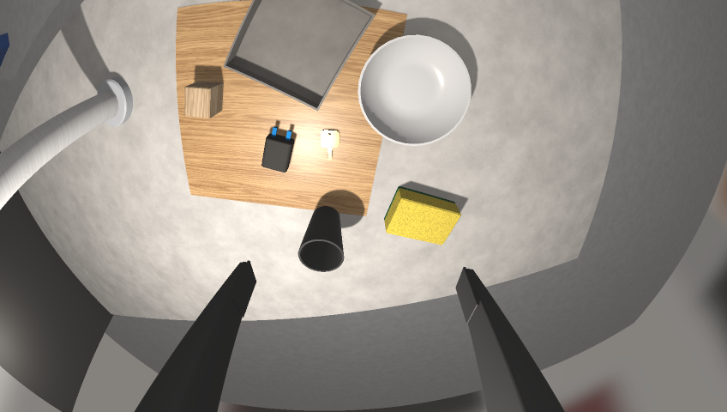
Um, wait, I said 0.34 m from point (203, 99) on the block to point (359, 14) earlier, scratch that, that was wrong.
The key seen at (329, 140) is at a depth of 0.388 m.
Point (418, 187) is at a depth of 0.443 m.
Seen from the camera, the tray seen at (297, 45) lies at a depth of 0.306 m.
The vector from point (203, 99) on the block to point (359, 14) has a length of 0.235 m.
